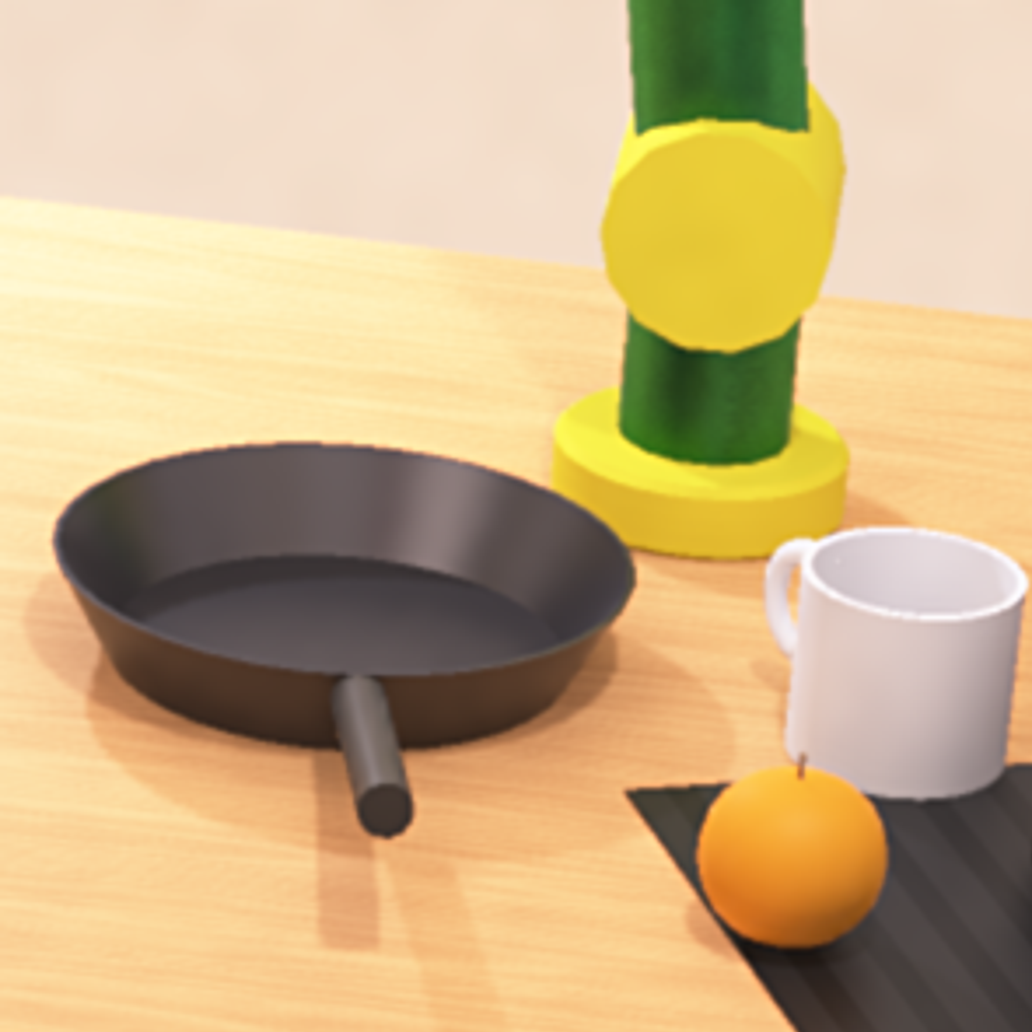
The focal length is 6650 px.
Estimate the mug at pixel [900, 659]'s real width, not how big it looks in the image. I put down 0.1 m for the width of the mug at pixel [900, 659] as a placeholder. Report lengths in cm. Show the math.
Distance from the camera: about 268.6 cm
Edges: (792, 662), (1016, 662)
Apparent size = 1016 - 792 = 224 px
Physical size = distance from the camera * apparent size / focal length = 268.6 * 224 / 6650 = 9.0 cm
